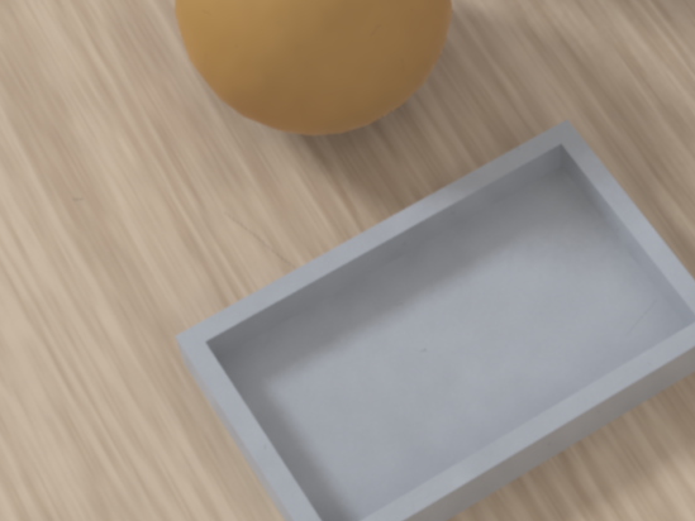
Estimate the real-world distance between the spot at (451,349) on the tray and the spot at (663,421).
Looks like 5 centimetres.
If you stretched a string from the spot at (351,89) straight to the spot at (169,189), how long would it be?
About 5.7 centimetres apart.
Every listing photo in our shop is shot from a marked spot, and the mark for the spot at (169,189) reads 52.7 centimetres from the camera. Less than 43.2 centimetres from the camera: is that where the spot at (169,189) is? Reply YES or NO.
NO
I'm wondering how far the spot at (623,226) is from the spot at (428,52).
It comes to 5.9 centimetres.
